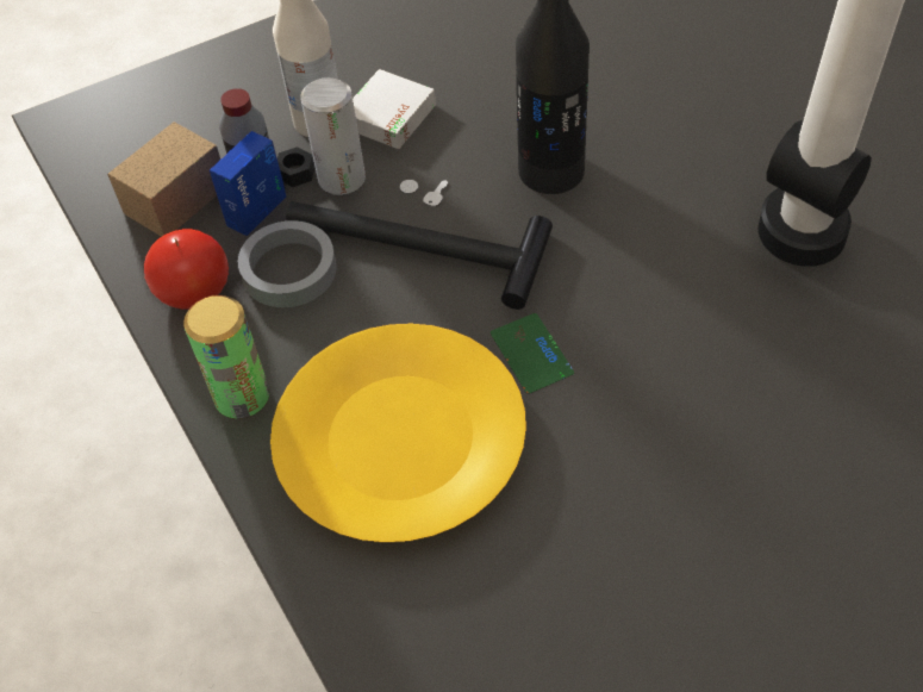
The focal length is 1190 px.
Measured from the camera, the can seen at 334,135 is 126 cm away.
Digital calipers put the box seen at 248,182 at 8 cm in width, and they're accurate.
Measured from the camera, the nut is 136 cm away.
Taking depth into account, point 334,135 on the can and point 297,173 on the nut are 10 cm apart.
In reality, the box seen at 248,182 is 8 cm wide.
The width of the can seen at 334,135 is 5 cm.
